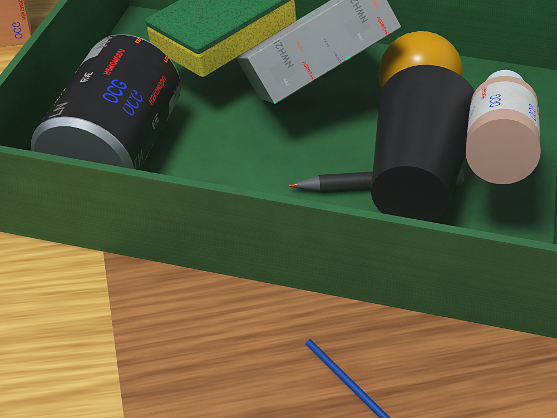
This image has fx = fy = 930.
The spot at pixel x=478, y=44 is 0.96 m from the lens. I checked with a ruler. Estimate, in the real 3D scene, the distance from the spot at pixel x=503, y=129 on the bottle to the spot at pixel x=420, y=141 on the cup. 0.069 m
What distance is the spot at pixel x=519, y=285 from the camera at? 0.679 m
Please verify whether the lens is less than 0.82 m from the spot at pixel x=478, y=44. No
